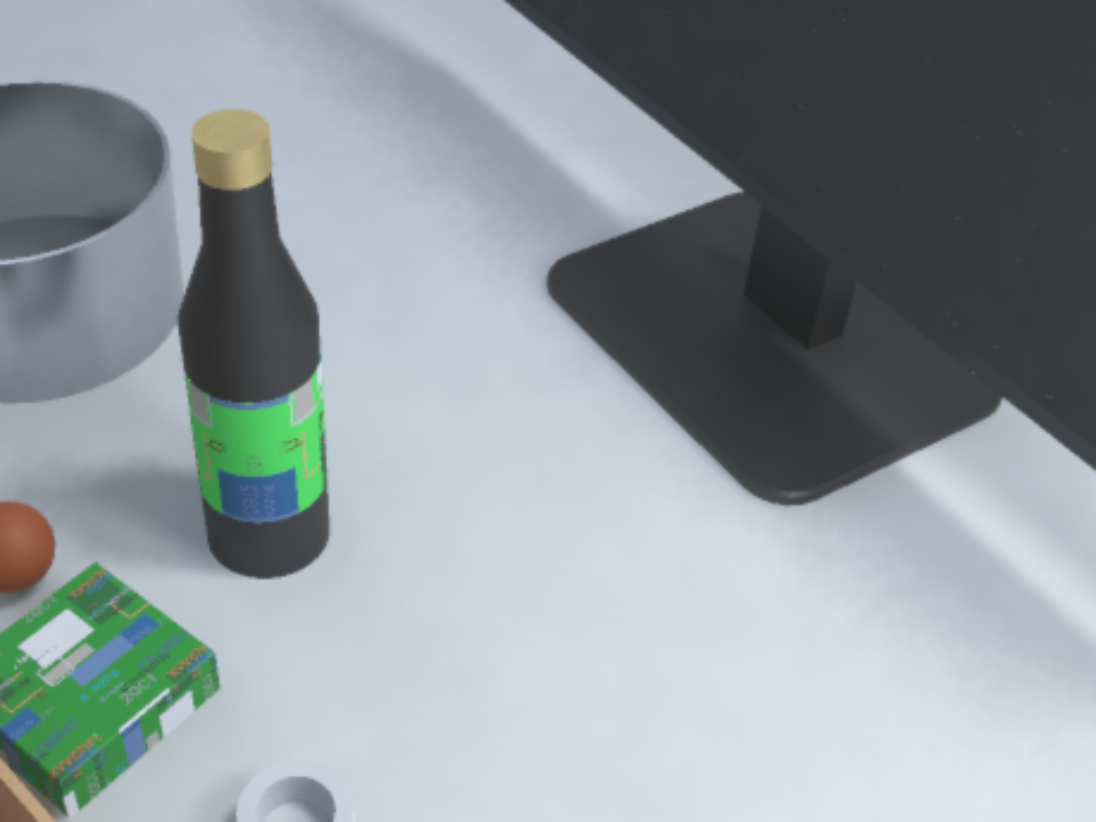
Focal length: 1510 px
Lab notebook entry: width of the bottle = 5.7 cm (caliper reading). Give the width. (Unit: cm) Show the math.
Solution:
Actual span = 5.7 cm (given)
Answer: 5.7 cm
